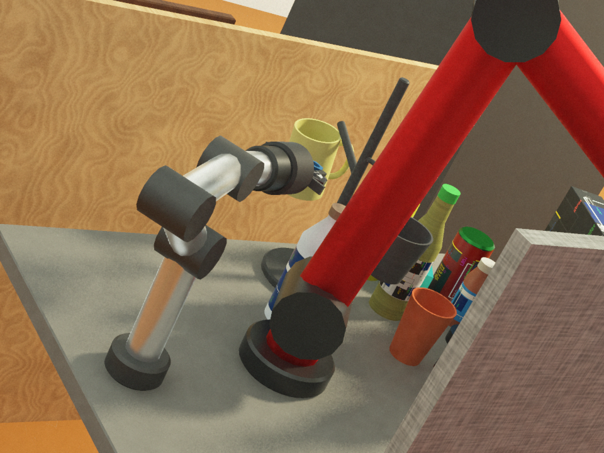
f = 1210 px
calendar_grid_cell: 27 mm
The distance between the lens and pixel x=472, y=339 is 940 mm.
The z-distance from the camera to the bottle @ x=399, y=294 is 1886 mm.
